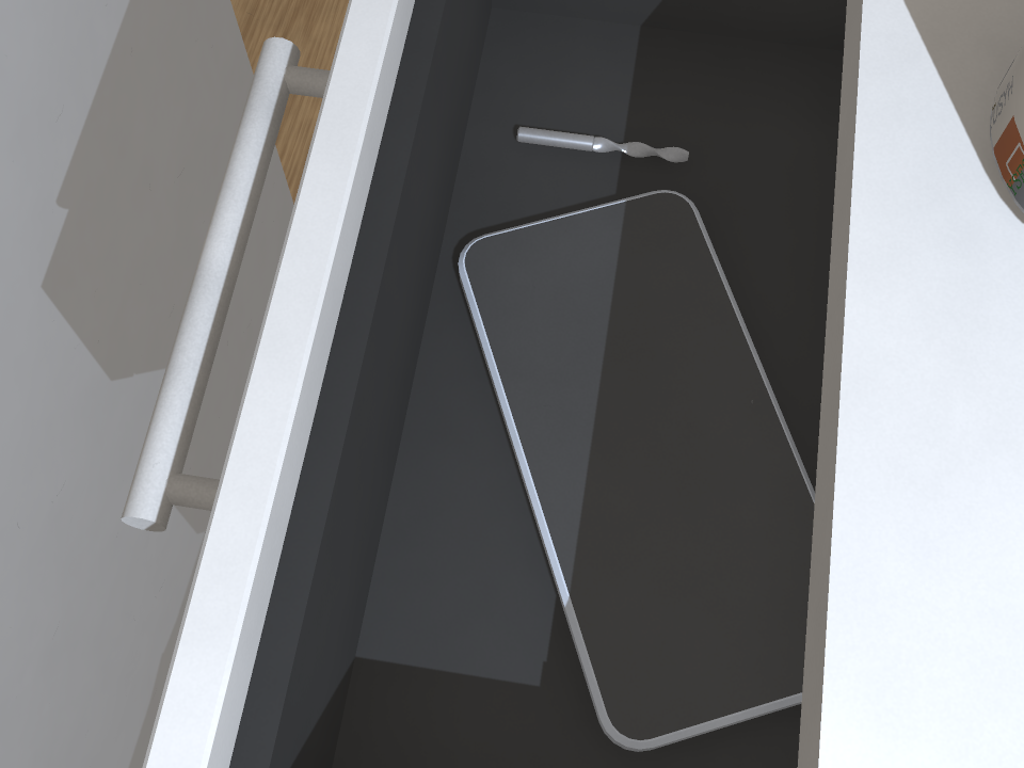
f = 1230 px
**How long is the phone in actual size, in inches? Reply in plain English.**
Along its longest axis, the phone measures 6.2 inches.

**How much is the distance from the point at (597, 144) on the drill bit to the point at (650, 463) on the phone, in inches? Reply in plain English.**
Going straight from the point at (597, 144) on the drill bit to the point at (650, 463) on the phone covers 4.4 inches.

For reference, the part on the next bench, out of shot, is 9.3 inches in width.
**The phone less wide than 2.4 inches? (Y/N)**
N

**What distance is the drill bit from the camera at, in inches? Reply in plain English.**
Relative to the camera, the drill bit sits at a depth of 15.6 inches.

